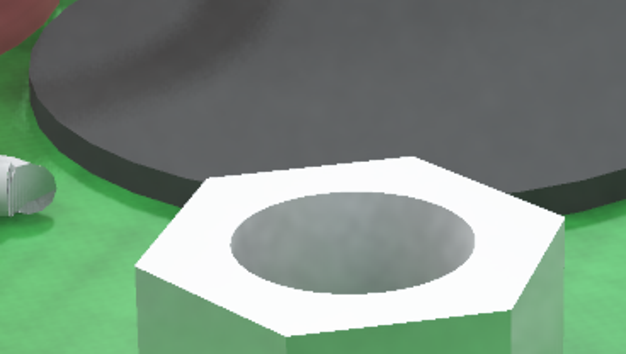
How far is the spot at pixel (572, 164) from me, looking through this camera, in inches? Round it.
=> 16 inches
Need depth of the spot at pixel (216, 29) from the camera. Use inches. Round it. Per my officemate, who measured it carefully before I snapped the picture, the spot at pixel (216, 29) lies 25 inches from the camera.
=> 25 inches
